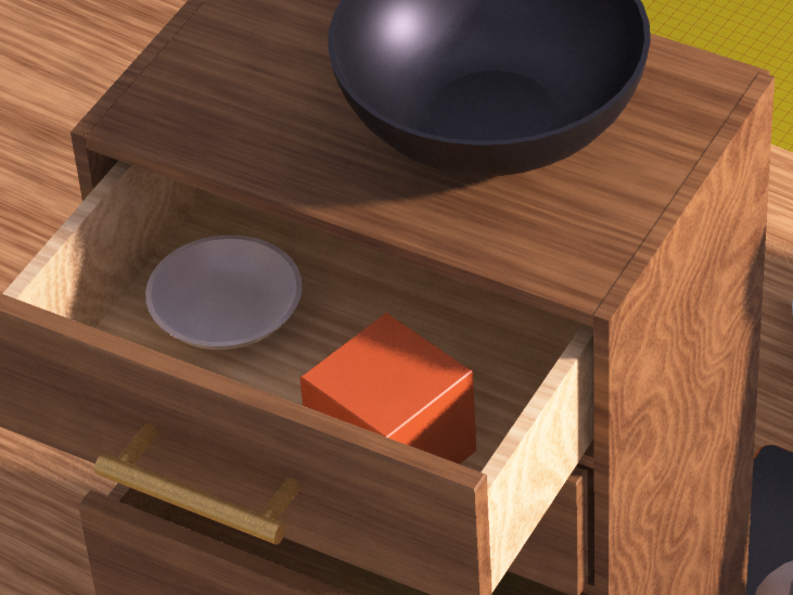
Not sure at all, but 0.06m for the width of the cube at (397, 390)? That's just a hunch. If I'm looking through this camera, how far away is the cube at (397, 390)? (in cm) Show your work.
True size ≈ 7.5 cm
Opposite edges: (330, 354), (473, 407)
Size in pixels = √((473 − 330)² + (407 − 354)²) = 153 px
Focal length ≈ 3010 px
Distance from the camera = focal length × true size / size in pixels = 3010 × 7.5 / 153 = 147.5 cm
